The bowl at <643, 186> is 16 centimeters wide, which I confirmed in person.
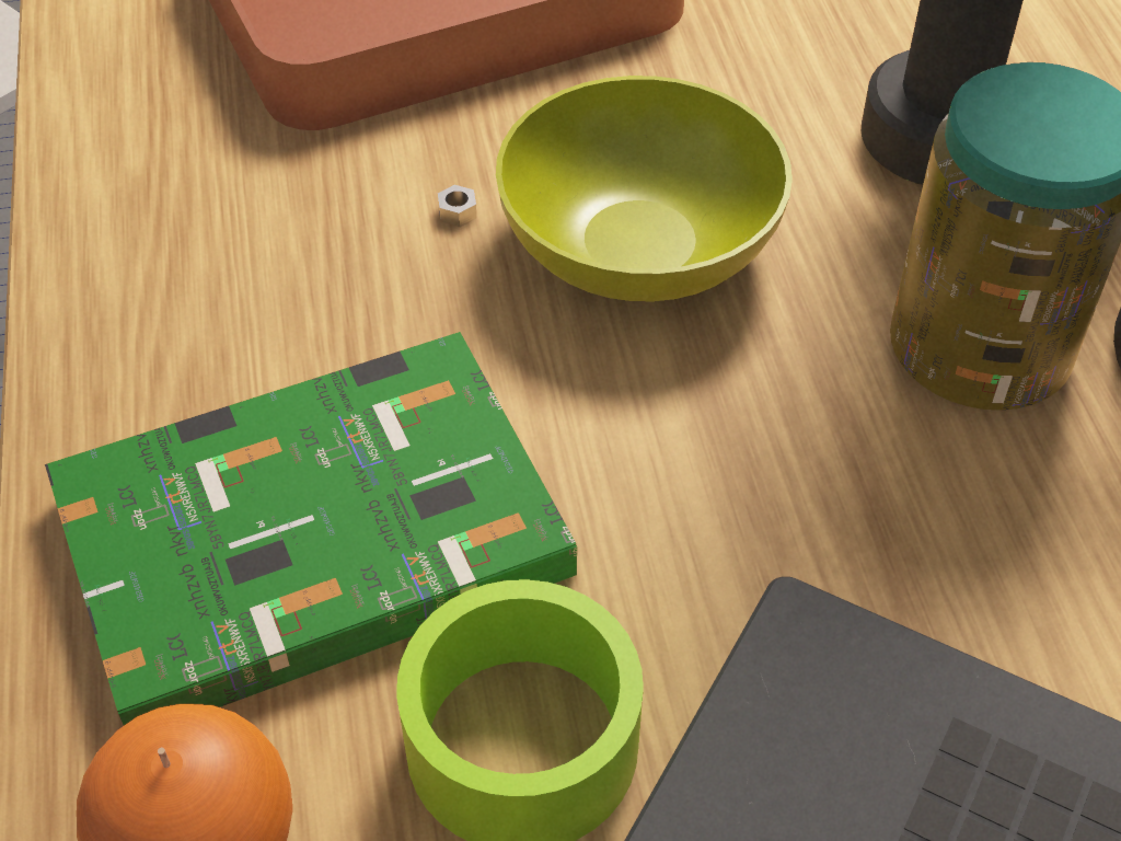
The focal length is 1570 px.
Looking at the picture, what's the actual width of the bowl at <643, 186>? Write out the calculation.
True size = 16.0 cm (as stated)
So the width is 16.0 cm.
